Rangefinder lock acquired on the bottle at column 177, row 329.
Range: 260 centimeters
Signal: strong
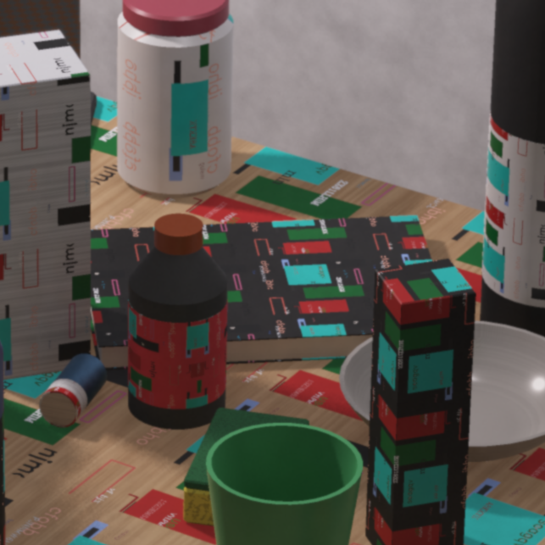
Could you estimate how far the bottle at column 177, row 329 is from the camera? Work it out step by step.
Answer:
Depth = 260.0 cm (as stated)
There's nothing to calculate: the depth is 260.0 cm.
